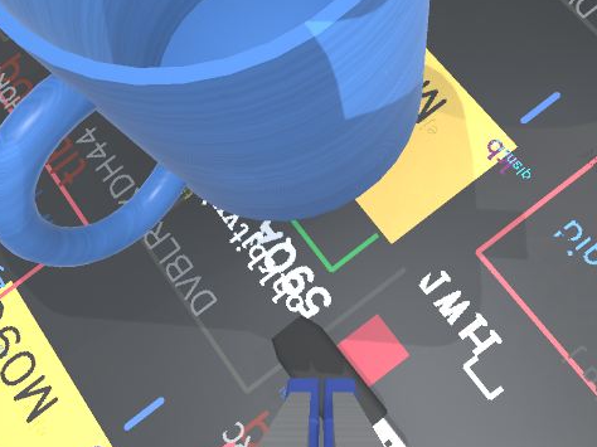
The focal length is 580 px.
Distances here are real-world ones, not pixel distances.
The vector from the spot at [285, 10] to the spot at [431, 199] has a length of 79 mm.
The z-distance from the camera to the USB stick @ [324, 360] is 163 mm.
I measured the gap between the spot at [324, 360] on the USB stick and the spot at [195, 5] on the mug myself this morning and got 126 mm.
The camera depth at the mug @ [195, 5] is 202 mm.
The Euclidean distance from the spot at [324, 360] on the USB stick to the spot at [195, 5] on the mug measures 126 mm.
